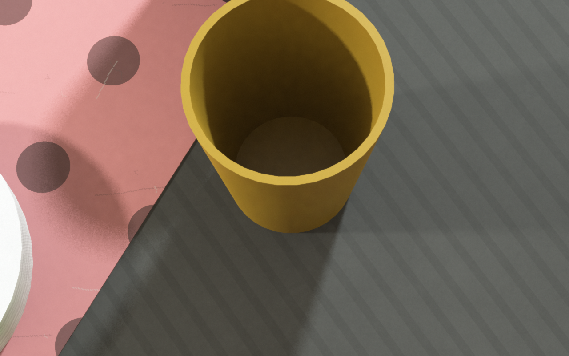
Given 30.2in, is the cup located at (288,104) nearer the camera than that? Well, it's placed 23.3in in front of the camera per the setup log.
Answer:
yes
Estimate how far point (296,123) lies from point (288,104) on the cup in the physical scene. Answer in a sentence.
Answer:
Taking depth into account, point (288,104) on the cup and point (296,123) are 0.5in apart.
